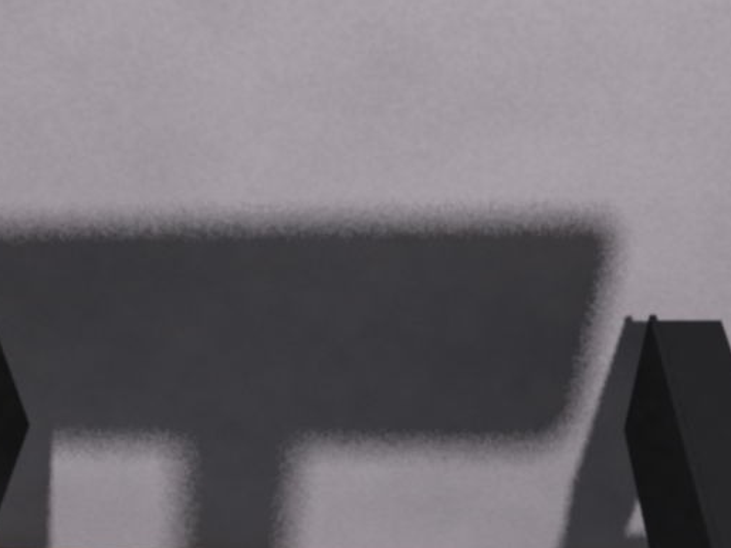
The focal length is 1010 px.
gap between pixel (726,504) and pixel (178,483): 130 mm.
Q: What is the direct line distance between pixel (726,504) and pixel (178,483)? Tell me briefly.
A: The vector from pixel (726,504) to pixel (178,483) has a length of 130 mm.
